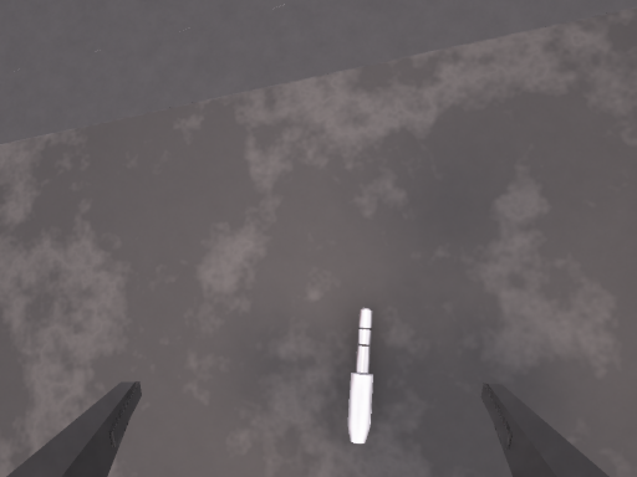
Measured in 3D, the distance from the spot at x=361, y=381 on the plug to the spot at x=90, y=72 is 1469 mm.
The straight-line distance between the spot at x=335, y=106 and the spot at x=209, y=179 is 78 mm.
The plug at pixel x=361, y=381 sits 208 mm from the camera.
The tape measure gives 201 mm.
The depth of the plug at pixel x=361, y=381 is 201 mm.
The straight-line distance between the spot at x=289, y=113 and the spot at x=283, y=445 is 162 mm.
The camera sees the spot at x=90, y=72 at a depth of 1332 mm.
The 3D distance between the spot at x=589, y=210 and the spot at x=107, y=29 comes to 1481 mm.
